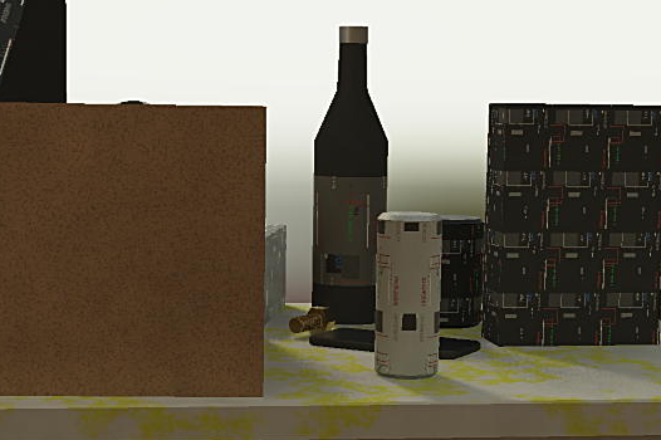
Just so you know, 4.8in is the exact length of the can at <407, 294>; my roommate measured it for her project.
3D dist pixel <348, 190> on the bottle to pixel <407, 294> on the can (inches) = 10.8
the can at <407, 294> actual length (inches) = 4.8
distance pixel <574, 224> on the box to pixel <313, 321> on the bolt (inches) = 9.3
